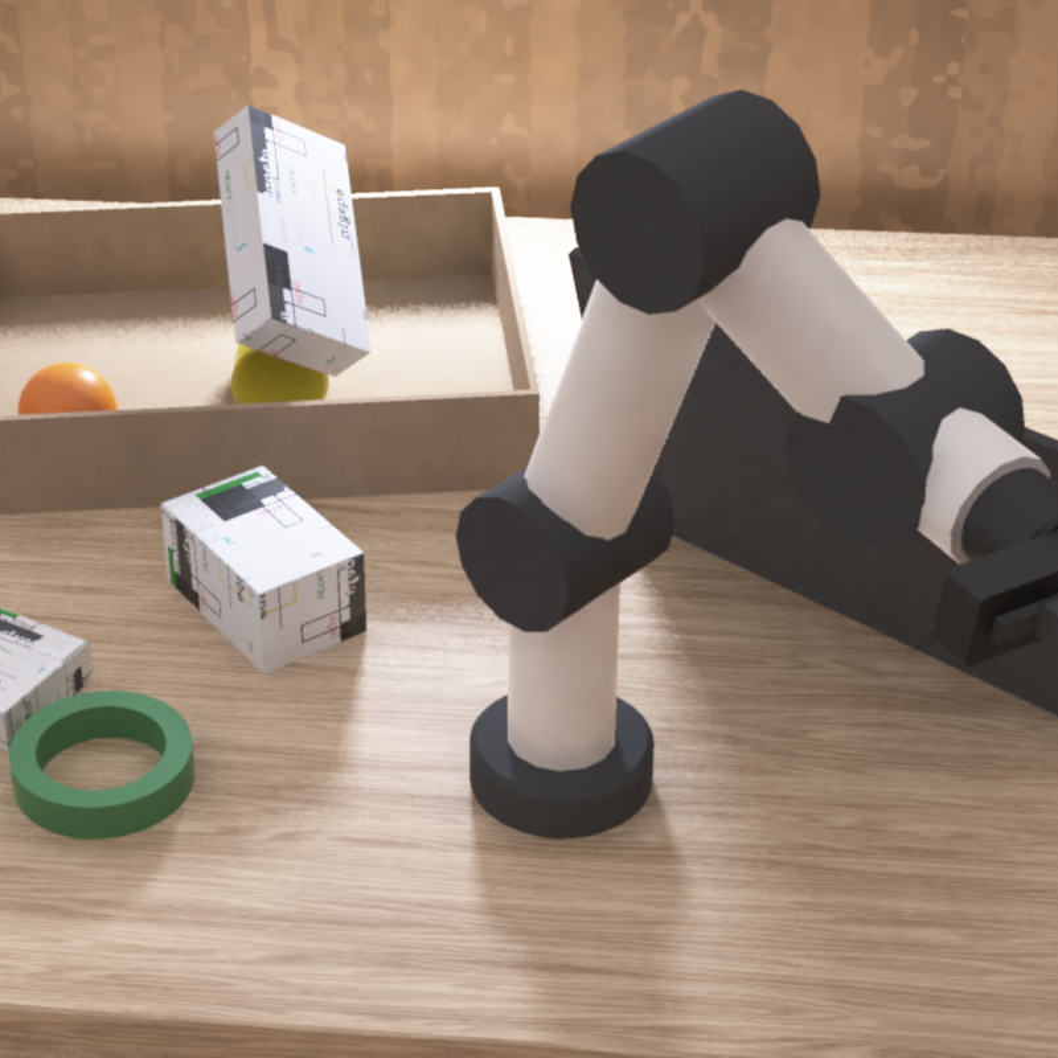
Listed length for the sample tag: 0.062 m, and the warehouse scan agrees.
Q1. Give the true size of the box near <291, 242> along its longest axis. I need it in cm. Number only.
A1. 18

